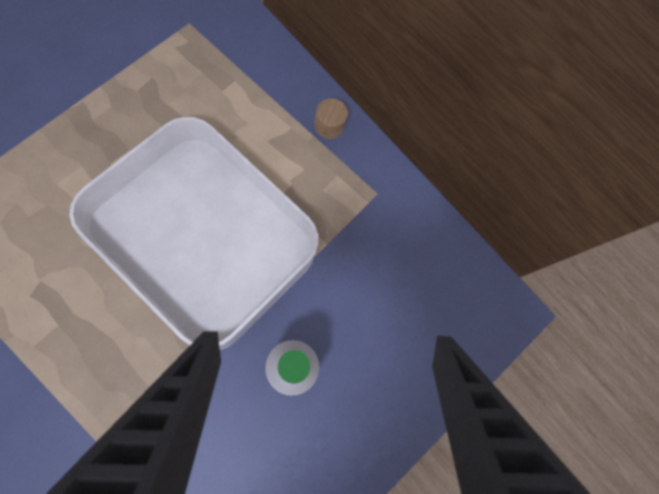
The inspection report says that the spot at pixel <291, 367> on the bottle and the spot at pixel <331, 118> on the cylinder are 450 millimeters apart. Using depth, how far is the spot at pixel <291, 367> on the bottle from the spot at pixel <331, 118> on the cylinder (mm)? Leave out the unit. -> 450
